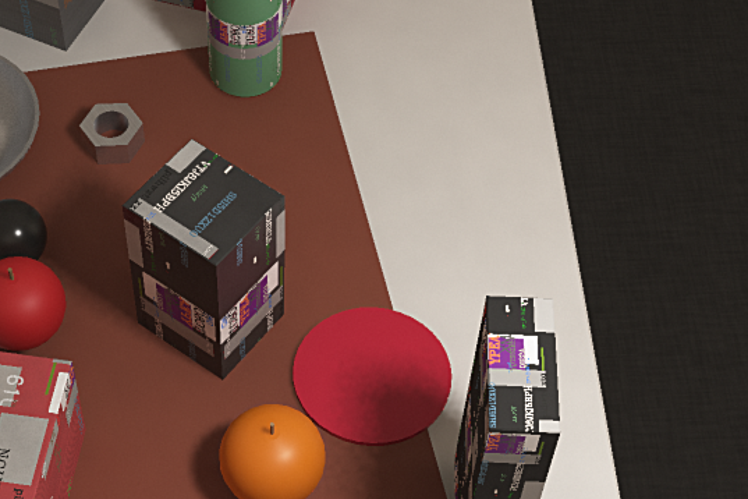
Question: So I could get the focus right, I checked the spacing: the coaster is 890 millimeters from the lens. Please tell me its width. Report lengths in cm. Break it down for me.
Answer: Distance ≈ 89.0 cm (given)
Opposite edges: (293, 376), (450, 376)
Apparent size = 450 − 293 = 157 px
Focal length ≈ 1570 px
Real size = distance × apparent size / focal length = 89.0 × 157 / 1570 = 8.9 cm
